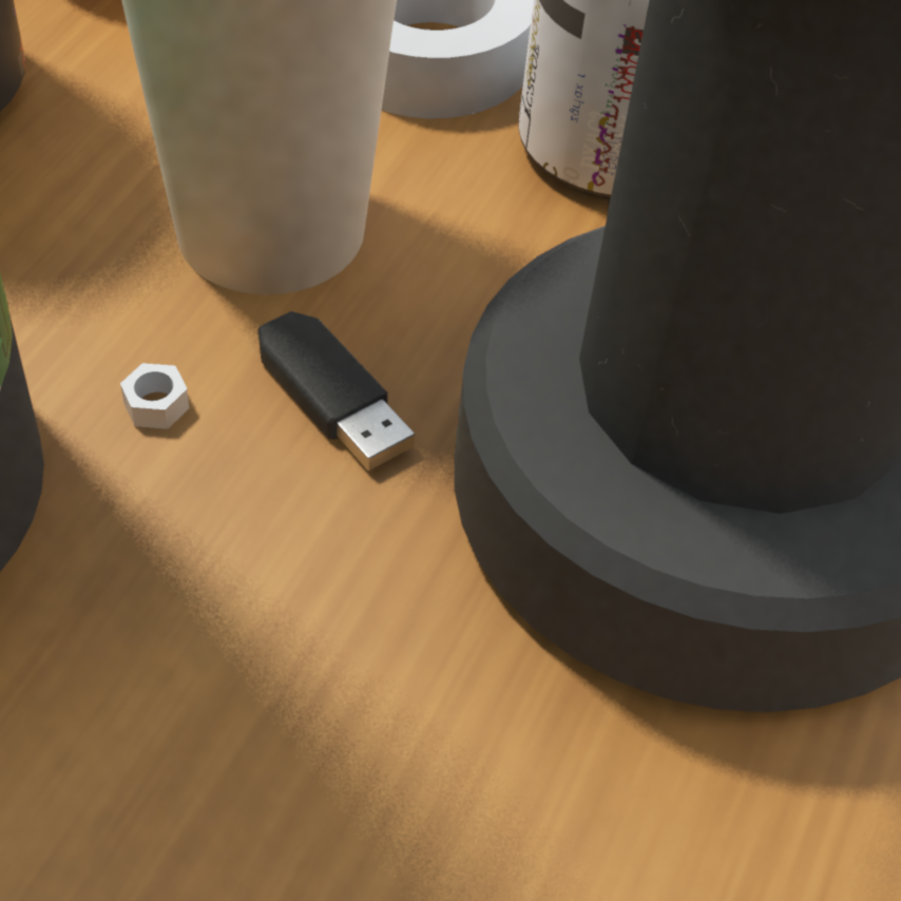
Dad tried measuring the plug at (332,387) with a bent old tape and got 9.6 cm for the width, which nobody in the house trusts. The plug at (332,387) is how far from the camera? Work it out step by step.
Physical span ~ 1.7 cm
Edges: (306, 413), (361, 364)
Span in the image = sqrt((361 - 306)**2 + (413 - 364)**2) = 74 px
Focal length ~ 1420 px
Depth = focal length * physical span / span in the image = 1420 * 1.7 / 74 = 32.6 cm
